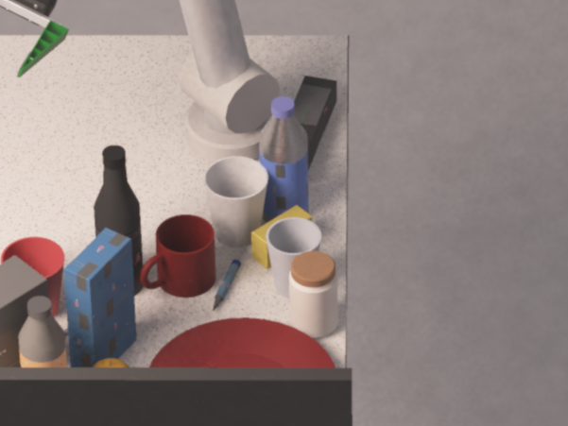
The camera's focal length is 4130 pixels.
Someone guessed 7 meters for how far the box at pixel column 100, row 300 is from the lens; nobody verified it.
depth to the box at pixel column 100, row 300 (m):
5.23
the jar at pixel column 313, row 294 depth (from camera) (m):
5.3
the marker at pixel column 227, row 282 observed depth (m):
5.42
